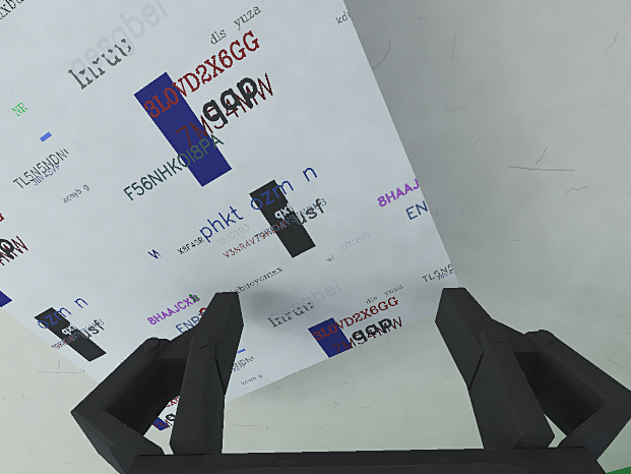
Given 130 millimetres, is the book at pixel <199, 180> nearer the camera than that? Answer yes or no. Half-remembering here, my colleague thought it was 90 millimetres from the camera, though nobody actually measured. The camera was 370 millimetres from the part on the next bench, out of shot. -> Yes.
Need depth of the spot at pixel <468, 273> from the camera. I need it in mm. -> 164
